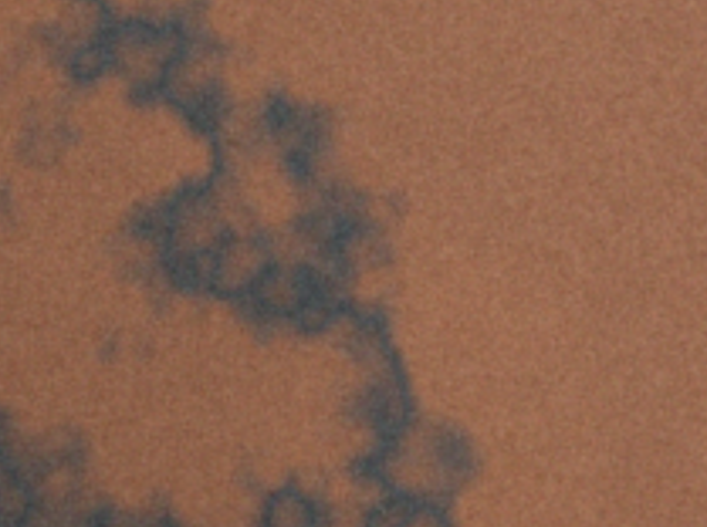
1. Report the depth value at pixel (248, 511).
approx. 14 cm
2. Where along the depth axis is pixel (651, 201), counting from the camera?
approx. 14.3 cm
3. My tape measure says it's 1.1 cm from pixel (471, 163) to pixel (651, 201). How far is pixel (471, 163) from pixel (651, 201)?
1.1 cm
